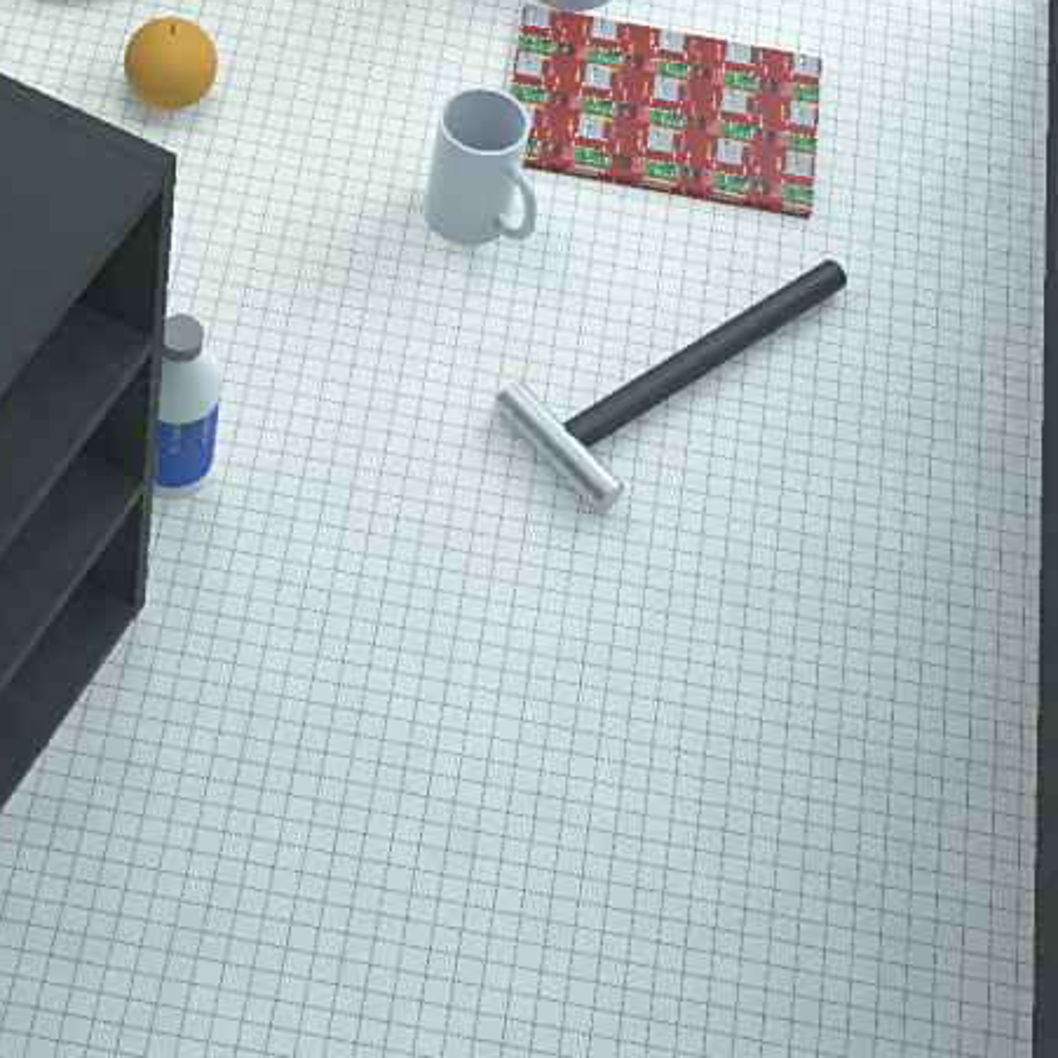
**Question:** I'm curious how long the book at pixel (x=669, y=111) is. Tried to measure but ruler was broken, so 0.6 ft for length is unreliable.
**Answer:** approx. 0.8 ft

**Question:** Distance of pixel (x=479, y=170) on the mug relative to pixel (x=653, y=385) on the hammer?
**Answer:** approx. 0.7 ft

